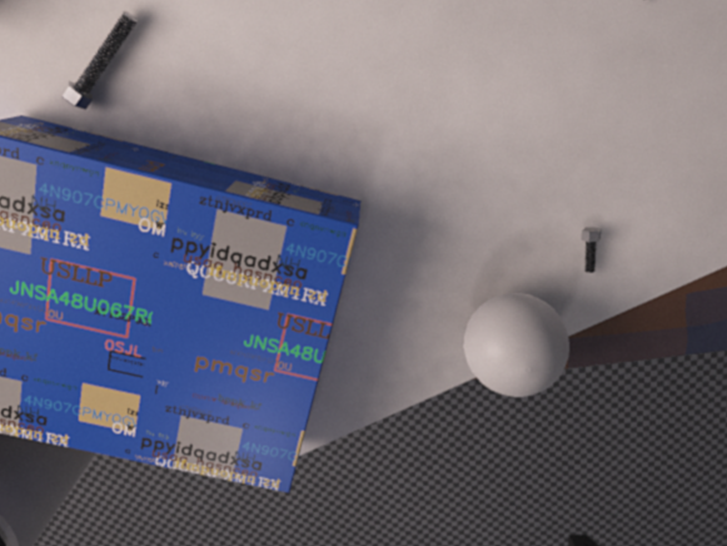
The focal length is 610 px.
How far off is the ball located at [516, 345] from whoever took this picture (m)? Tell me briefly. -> The ball located at [516, 345] sits 0.309 m from the camera.
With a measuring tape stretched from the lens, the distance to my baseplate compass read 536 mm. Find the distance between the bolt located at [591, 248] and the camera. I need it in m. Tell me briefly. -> The distance between the lens and the bolt located at [591, 248] is 0.339 m.
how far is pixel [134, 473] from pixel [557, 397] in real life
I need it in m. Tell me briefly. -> From pixel [557, 397] to pixel [134, 473] it is 0.853 m.
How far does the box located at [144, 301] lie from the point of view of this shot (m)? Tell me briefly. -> The range from the camera to the box located at [144, 301] is 0.308 m.
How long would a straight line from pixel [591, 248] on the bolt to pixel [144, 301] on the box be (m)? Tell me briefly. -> Pixel [591, 248] on the bolt and pixel [144, 301] on the box are 0.241 m apart.
